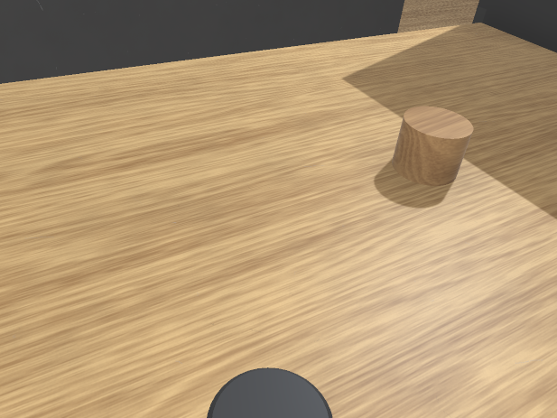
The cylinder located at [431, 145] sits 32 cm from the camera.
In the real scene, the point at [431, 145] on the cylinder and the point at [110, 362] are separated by 23 cm, point to point.
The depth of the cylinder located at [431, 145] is 32 cm.
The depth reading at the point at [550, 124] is 43.1 cm.
